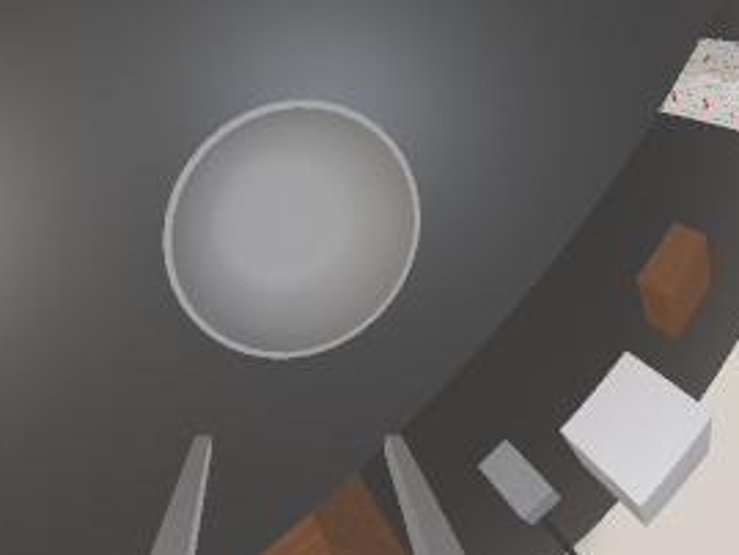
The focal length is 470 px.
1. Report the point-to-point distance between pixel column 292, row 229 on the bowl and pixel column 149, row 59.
The 3D distance between pixel column 292, row 229 on the bowl and pixel column 149, row 59 comes to 10.1 centimetres.
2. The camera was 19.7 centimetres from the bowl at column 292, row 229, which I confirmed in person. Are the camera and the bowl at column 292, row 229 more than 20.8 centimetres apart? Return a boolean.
false
